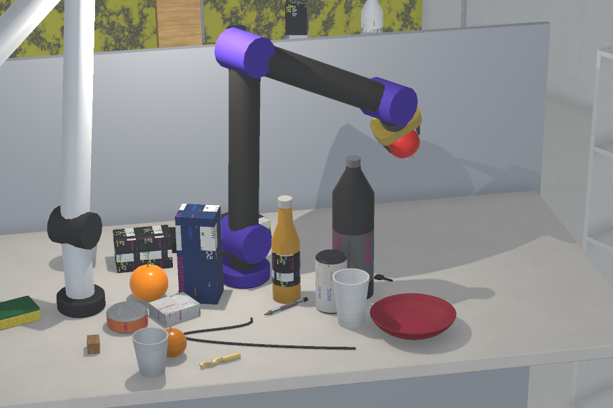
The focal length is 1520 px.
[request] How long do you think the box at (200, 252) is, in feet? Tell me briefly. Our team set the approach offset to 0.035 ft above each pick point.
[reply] 0.7 ft end to end.
